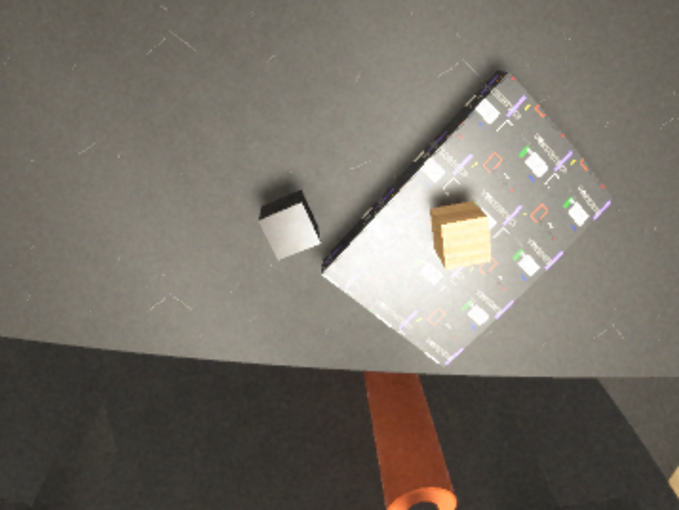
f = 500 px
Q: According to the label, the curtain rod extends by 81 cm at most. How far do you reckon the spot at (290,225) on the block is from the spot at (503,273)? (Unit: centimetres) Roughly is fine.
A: around 19 cm
